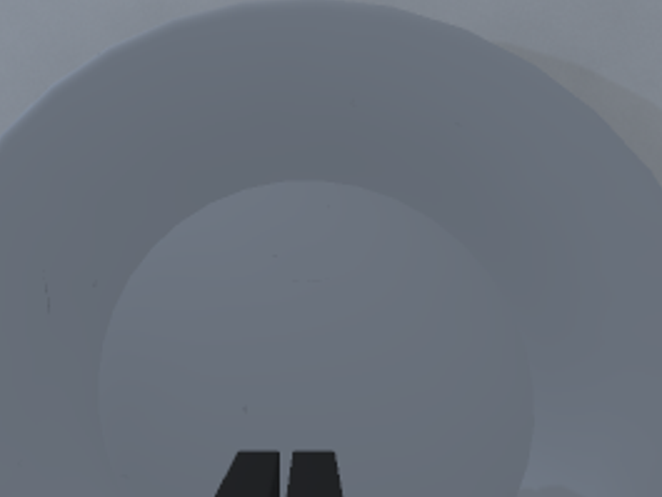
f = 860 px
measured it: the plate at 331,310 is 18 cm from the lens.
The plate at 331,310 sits 18 cm from the camera.
